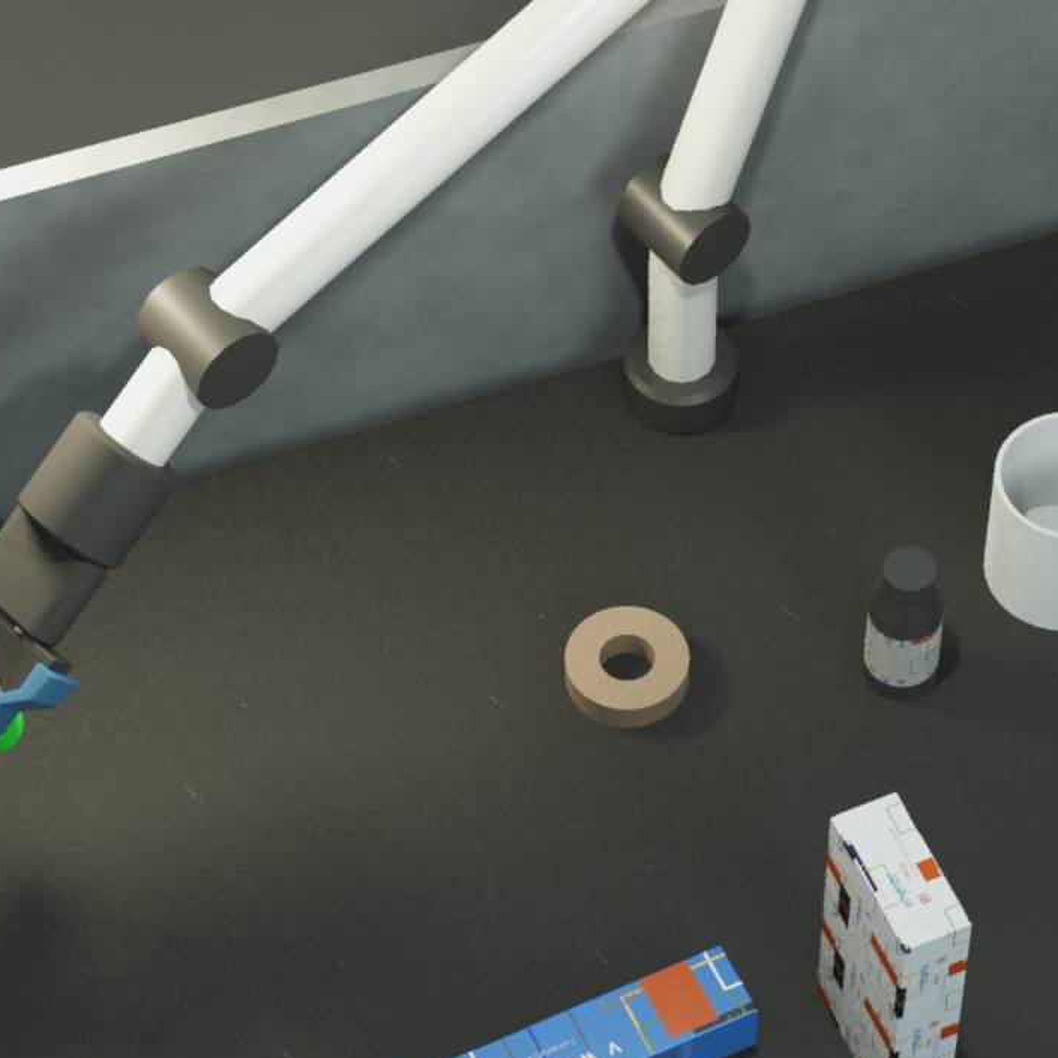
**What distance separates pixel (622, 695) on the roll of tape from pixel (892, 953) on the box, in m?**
Approximately 0.32 meters.

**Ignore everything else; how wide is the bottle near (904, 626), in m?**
Somewhere near 0.04 meters.

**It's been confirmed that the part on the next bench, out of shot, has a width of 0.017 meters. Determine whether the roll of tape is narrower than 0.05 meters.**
no

